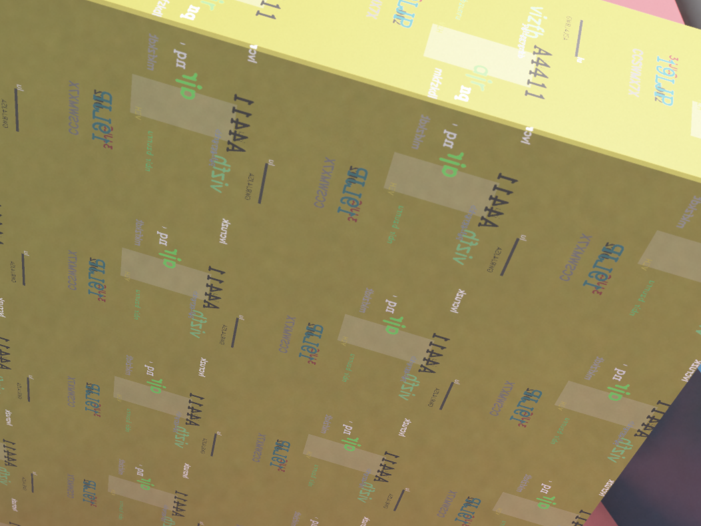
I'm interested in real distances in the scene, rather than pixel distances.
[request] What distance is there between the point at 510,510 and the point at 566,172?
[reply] Around 6 in.
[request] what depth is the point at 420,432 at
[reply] Around 14.3 in.
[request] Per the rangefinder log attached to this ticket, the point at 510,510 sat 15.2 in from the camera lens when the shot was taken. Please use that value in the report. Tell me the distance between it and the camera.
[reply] 15.2 in.
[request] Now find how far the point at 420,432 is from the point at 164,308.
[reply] Around 3.4 in.
